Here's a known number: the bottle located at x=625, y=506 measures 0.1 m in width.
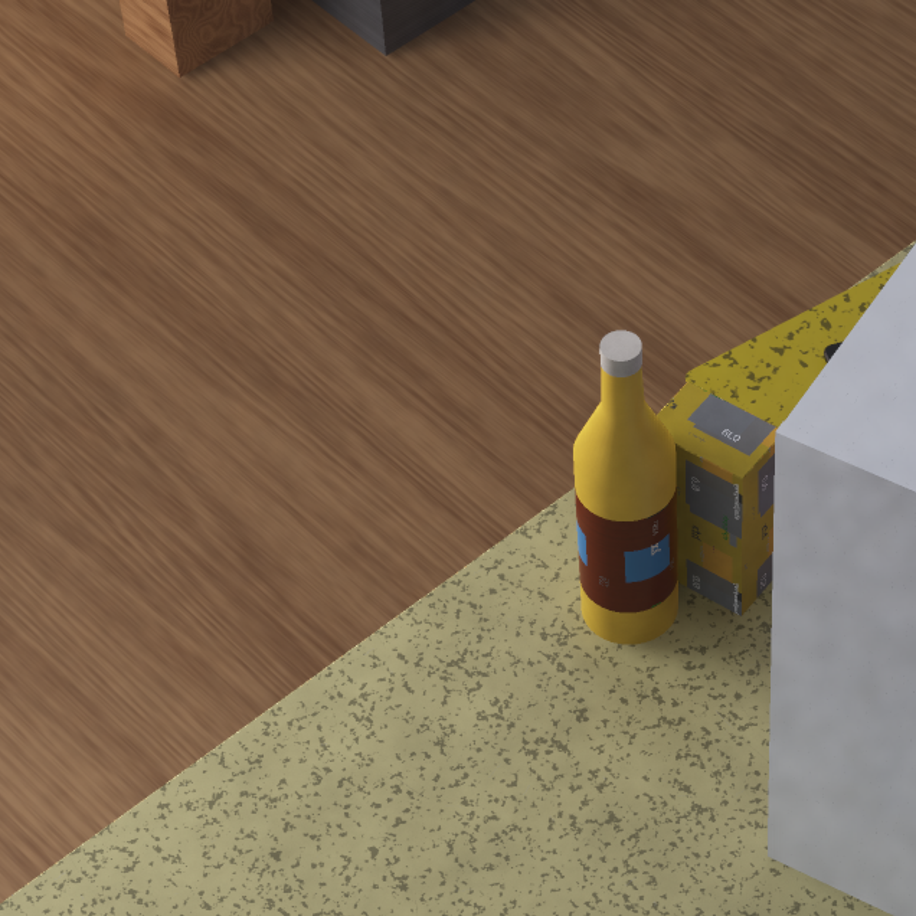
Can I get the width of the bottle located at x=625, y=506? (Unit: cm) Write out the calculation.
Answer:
True size ≈ 10.0 cm (as stated)
There's nothing to calculate: the width is 10.0 cm.
